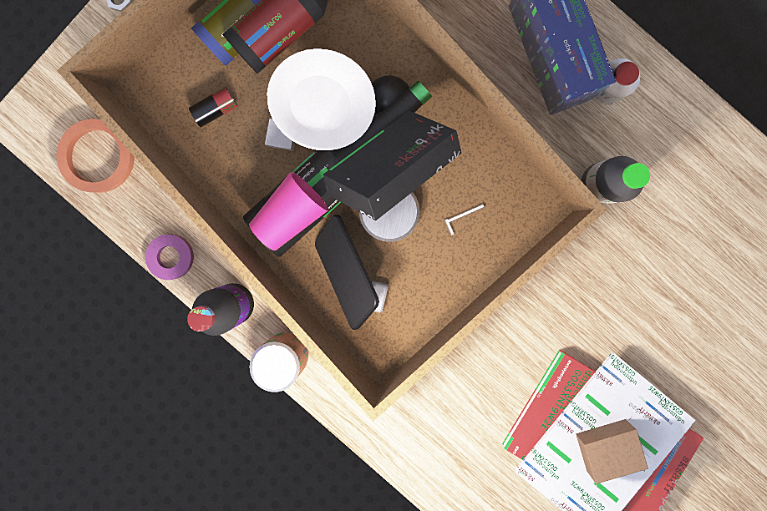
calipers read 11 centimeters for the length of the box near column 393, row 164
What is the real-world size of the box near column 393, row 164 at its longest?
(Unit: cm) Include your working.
Real span ≈ 11.0 cm (your figure)
So the length is 11.0 cm.
